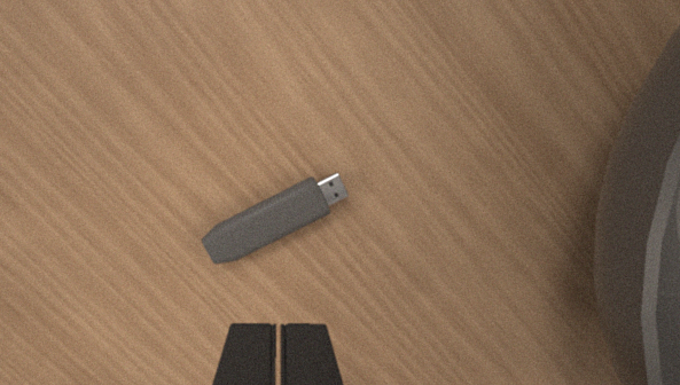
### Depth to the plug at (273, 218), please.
Roughly 140 millimetres from the viewpoint.

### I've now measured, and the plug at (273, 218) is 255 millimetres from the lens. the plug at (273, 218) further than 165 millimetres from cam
yes

